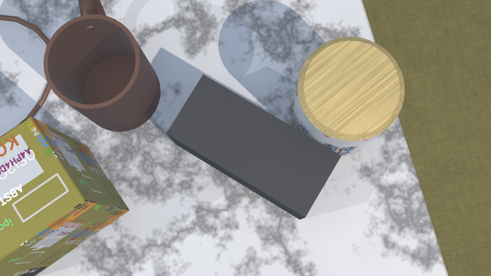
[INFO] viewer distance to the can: 50.5 cm
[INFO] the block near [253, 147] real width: 5.6 cm
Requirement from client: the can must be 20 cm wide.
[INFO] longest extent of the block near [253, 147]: 11.9 cm
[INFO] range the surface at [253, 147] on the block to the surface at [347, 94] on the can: 8.3 cm
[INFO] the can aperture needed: 7.2 cm
